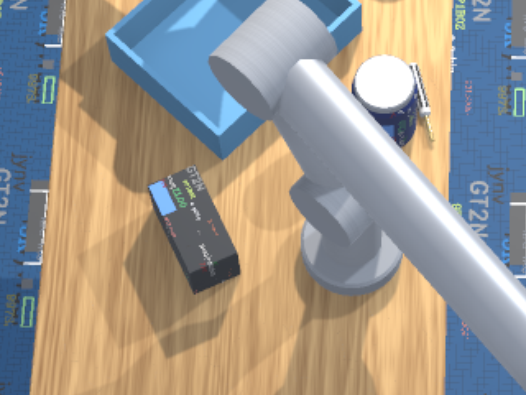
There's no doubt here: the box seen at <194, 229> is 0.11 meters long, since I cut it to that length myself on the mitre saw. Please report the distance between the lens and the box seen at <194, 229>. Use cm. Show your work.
True size: about 11.0 cm (given)
Edges: (169, 176), (219, 282)
Size in the image = sqrt((219 - 169)^2 + (282 - 176)^2) = 117 px
Focal length: about 2240 px
Distance = focal length * true size / size in the image = 2240 * 11.0 / 117 = 210.6 cm
